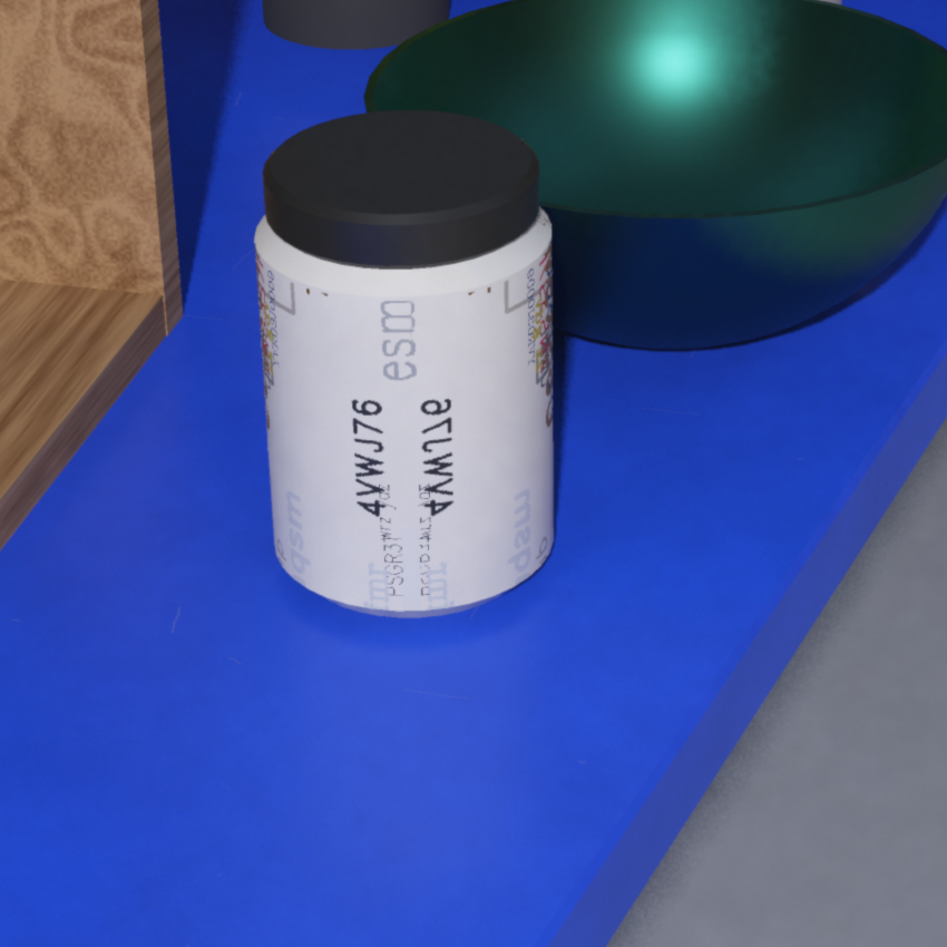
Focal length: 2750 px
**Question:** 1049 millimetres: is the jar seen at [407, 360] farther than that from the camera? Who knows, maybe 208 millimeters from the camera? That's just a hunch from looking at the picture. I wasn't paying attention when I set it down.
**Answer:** no

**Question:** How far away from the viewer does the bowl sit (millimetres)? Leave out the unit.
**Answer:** 950

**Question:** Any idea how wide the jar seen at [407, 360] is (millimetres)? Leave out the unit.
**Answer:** 75

